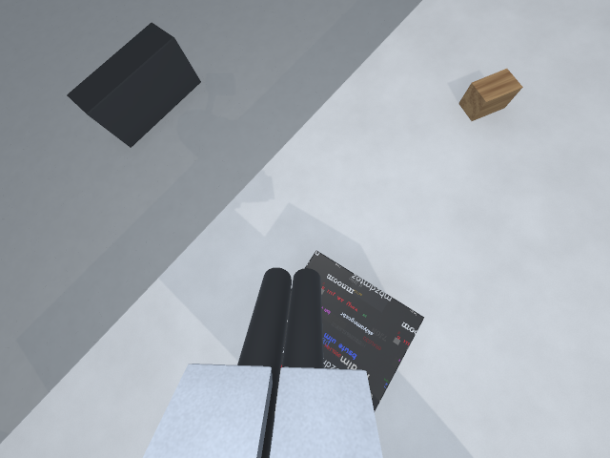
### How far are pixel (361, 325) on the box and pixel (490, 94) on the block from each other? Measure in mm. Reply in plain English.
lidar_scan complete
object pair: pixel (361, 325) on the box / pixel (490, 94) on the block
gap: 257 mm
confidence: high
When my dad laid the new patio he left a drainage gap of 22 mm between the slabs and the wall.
It comes to 257 mm.

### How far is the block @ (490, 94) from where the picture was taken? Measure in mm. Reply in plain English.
It's 252 mm away.

